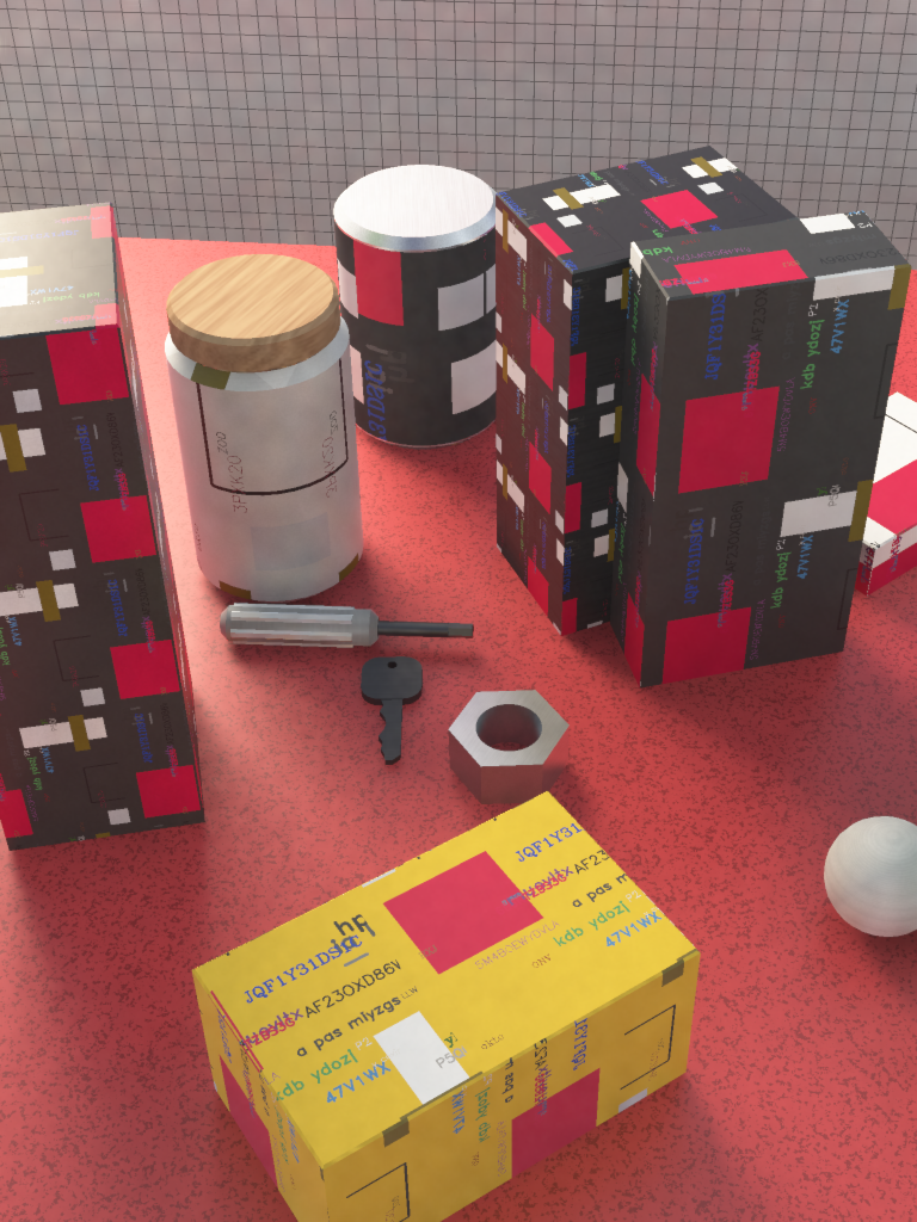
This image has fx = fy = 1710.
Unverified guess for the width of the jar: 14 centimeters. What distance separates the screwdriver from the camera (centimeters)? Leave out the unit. 68
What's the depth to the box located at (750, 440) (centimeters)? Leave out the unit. 60
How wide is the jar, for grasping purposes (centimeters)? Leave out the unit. 7
